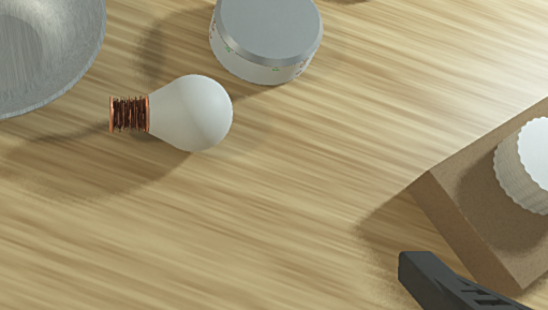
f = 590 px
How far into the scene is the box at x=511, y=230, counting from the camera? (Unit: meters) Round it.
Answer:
~0.42 m
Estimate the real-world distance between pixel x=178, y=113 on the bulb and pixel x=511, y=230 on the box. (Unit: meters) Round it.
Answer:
~0.23 m
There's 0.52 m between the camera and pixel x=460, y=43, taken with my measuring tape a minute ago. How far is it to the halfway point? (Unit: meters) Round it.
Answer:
0.26 m
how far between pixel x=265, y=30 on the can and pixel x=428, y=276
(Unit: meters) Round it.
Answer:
~0.31 m
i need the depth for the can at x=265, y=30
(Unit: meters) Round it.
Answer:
~0.43 m
